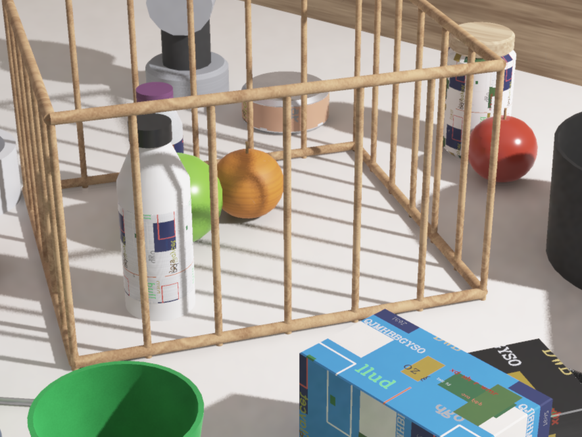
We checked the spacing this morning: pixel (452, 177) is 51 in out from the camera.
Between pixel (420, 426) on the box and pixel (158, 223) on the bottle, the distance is 13 in.
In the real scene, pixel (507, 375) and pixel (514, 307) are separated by 10 in, point to point.
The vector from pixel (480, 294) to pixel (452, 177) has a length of 10 in.
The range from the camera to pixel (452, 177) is 51 in.
